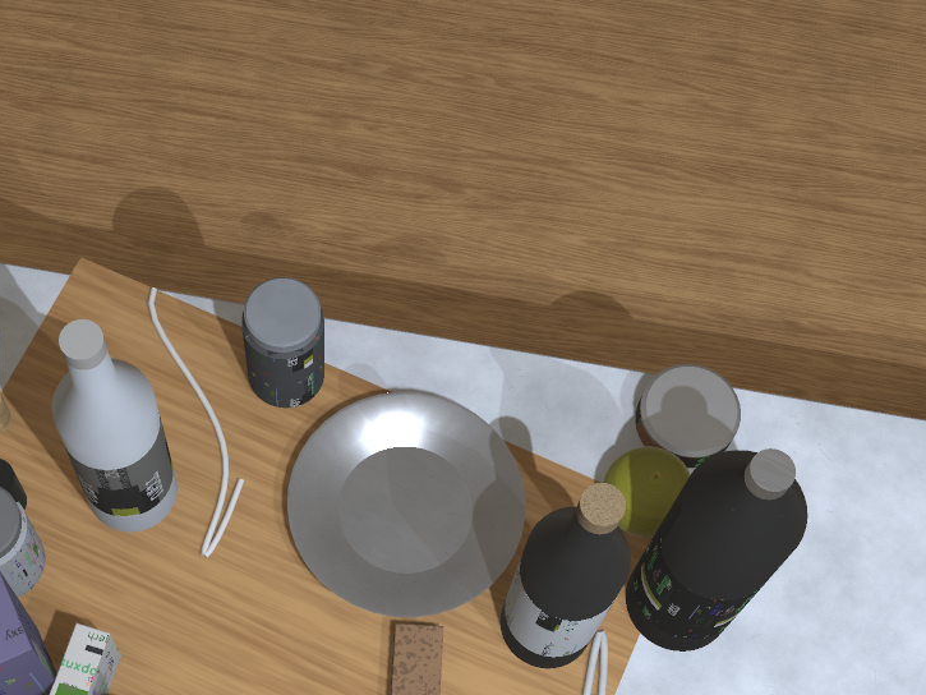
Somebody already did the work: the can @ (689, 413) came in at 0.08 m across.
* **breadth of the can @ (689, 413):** 0.08 m
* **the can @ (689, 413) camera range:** 1.32 m
